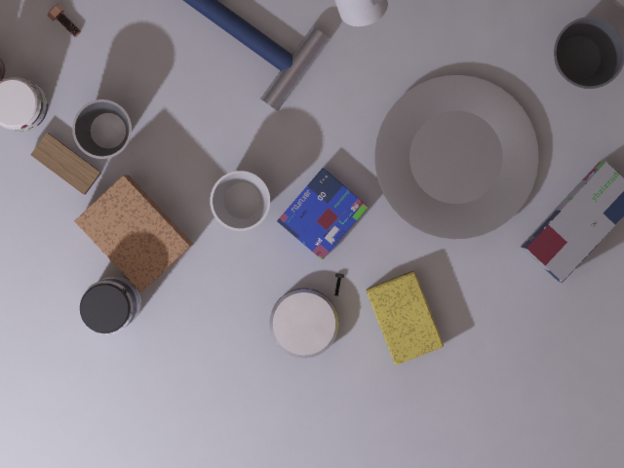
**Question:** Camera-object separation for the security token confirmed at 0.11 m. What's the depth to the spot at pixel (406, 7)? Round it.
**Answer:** 2.8 m.

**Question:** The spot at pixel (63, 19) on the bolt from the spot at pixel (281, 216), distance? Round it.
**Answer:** 0.4 m.

